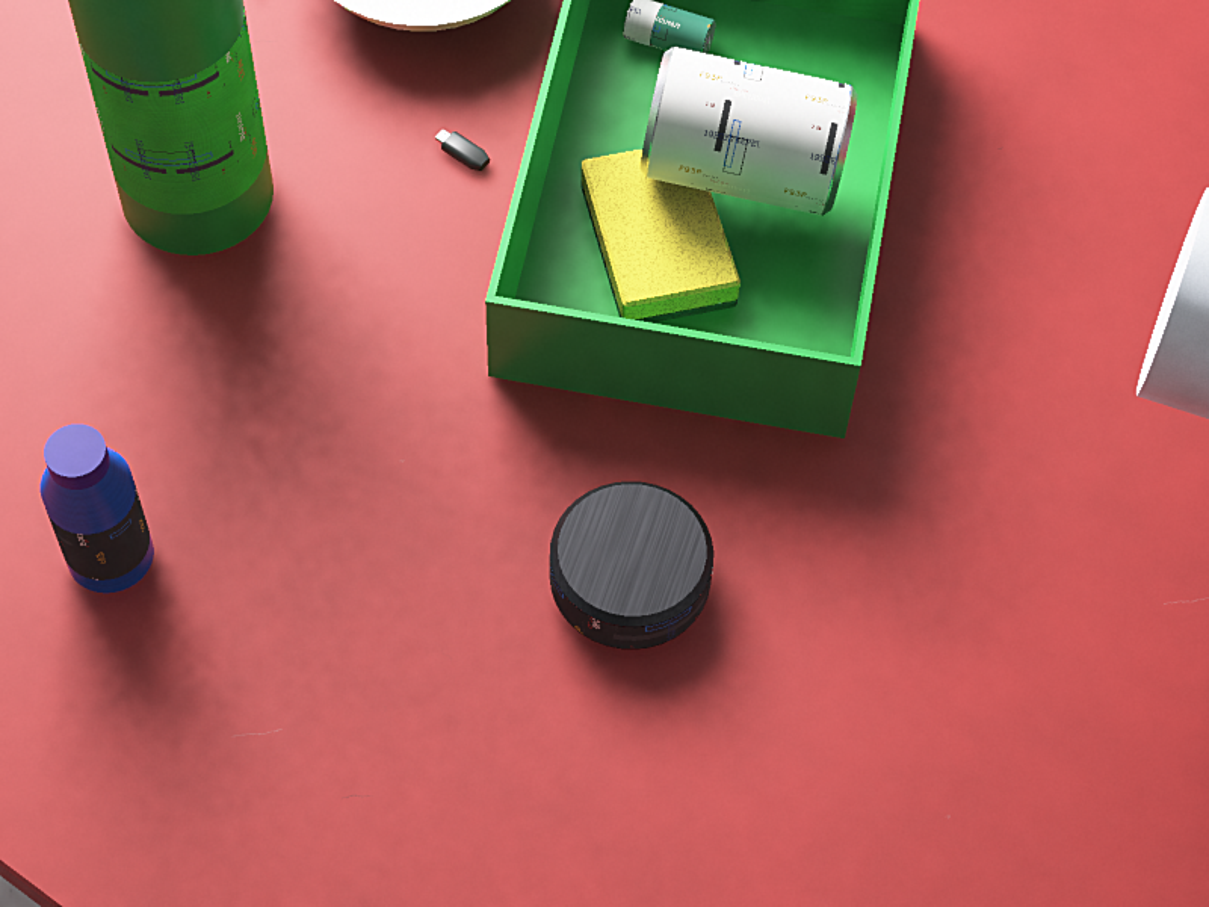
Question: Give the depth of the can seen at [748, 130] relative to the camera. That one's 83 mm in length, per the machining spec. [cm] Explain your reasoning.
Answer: Real size ~ 8.3 cm (your figure)
Edge pixels: (650, 110), (845, 152)
Apparent size = sqrt((845 - 650)**2 + (152 - 110)**2) = 199 px
Focal length ~ 2350 px
Depth = focal length * real size / apparent size = 2350 * 8.3 / 199 = 98.0 cm
